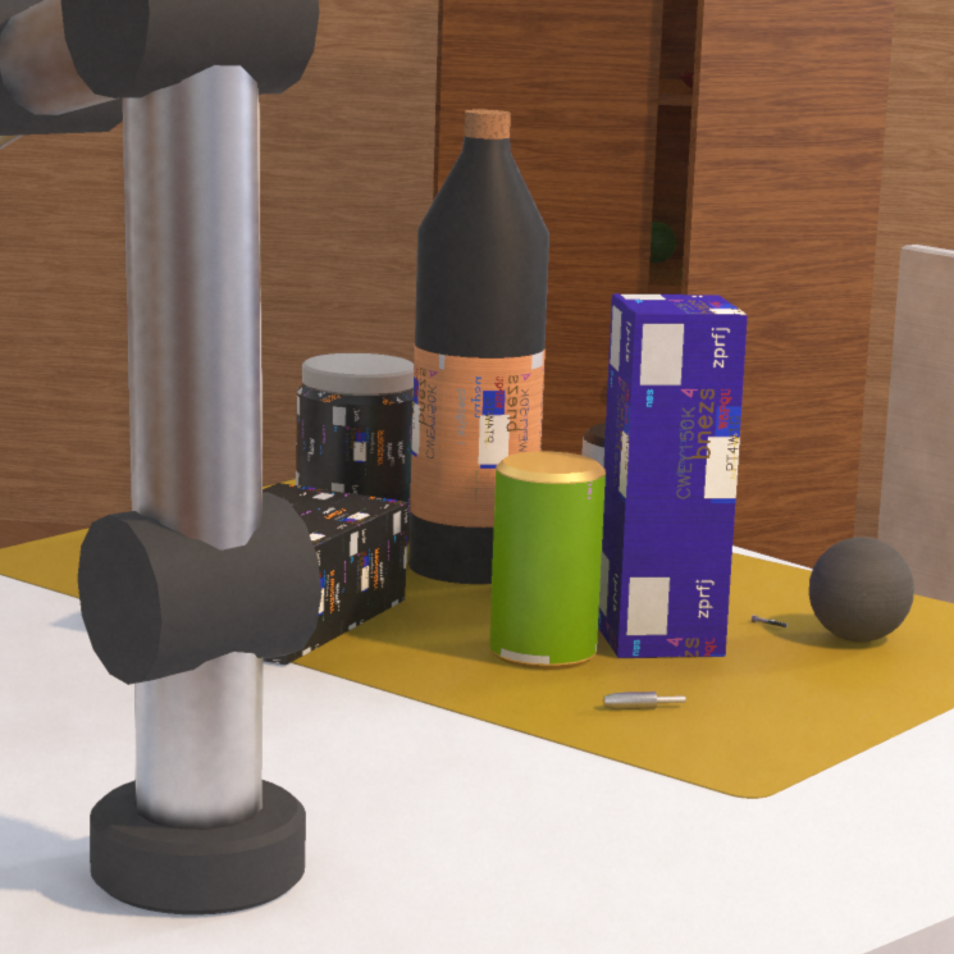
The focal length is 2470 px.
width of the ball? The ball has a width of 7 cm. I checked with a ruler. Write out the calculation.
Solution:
Real size ≈ 7.0 cm (as stated)
There's nothing to calculate: the width is 7.0 cm.
